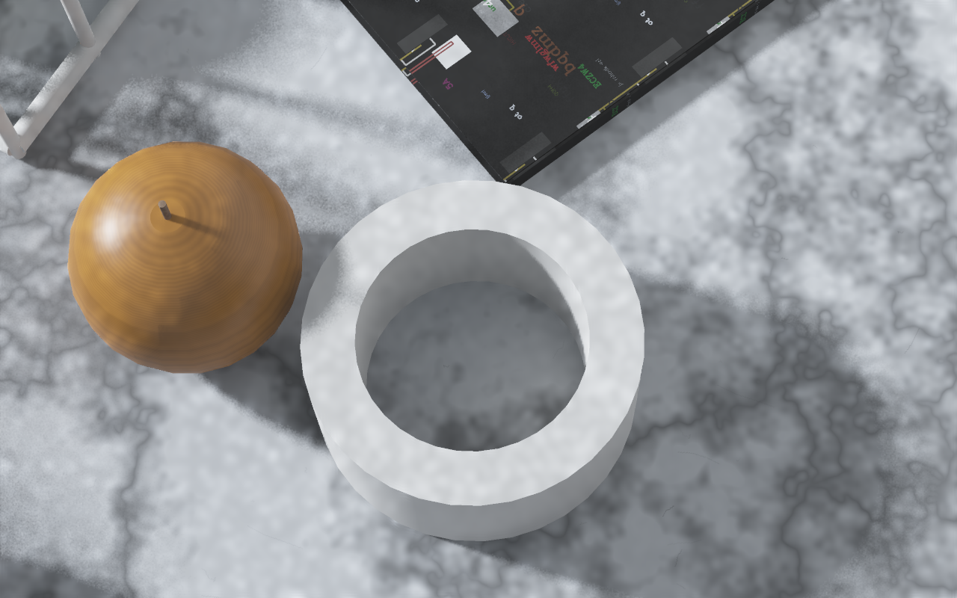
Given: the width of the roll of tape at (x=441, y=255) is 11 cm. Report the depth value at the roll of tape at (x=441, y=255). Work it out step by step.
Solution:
Actual size ≈ 11.0 cm (from the question)
Endpoints: (315, 413), (639, 305)
Apparent size = √((639 - 315)² + (413 - 305)²) = 342 px
Focal length ≈ 1980 px
Depth = focal length × actual size / apparent size = 1980 × 11.0 / 342 = 63.7 cm
